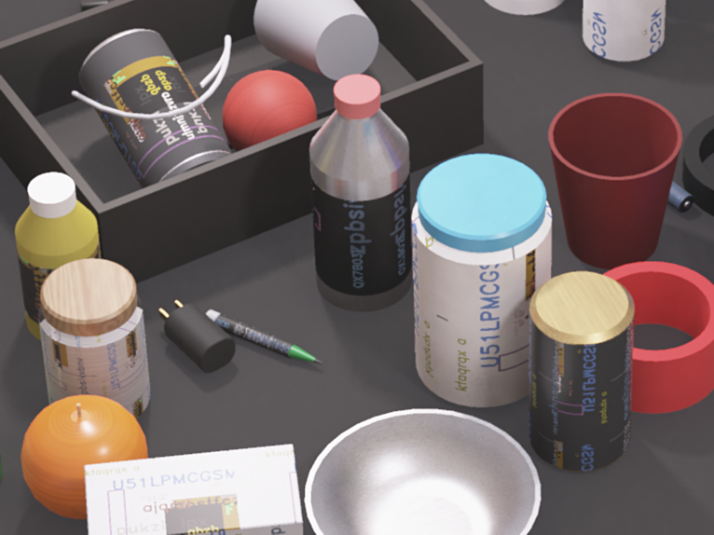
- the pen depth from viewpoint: 2.27 m
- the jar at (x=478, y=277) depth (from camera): 2.15 m
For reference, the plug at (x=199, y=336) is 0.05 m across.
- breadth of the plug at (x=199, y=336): 0.05 m
